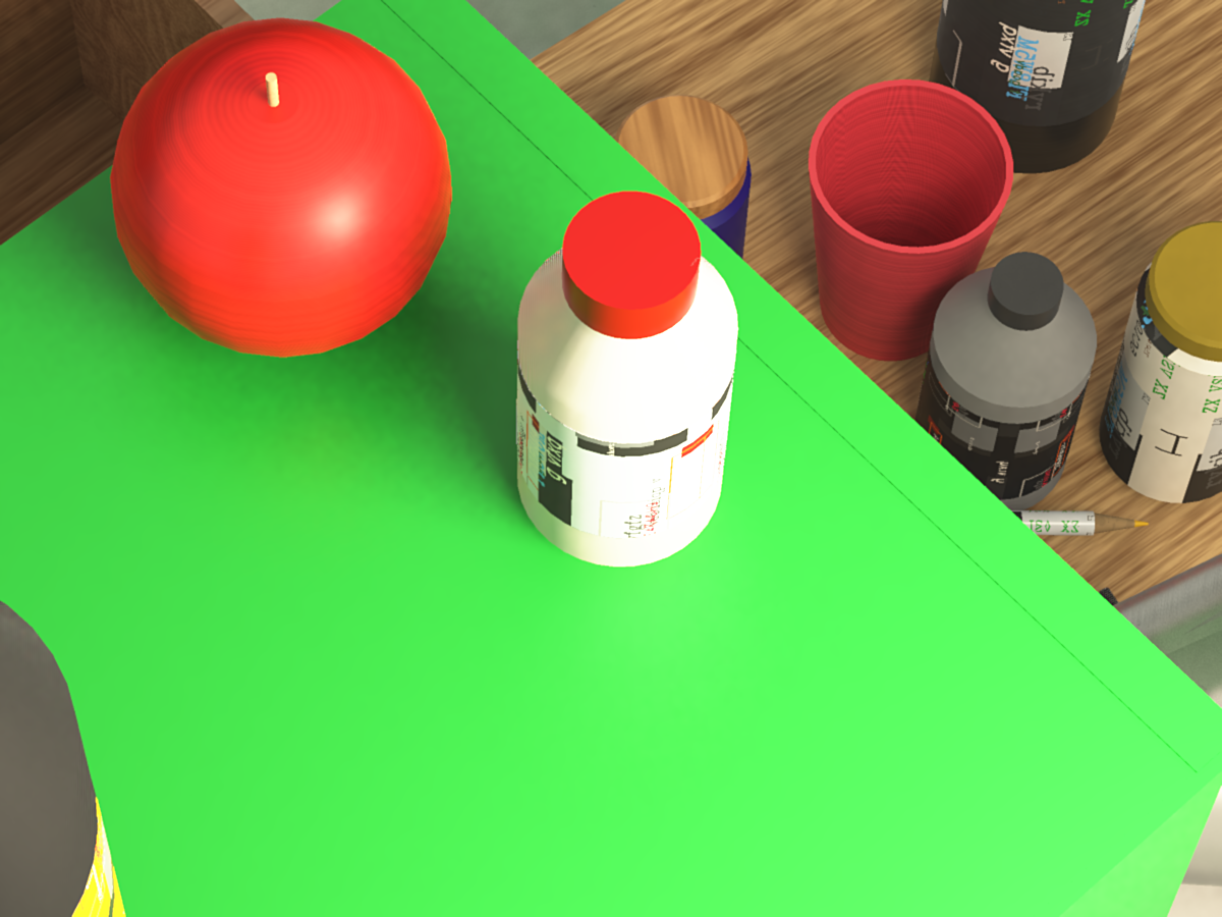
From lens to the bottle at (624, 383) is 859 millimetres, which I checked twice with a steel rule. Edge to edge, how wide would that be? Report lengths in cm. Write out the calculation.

Distance ≈ 85.9 cm (your figure)
Endpoints: (517, 378), (732, 378)
Size in pixels = 732 - 517 = 215 px
Focal length ≈ 3830 px
Physical size = distance × size in pixels / focal length = 85.9 × 215 / 3830 = 4.8 cm
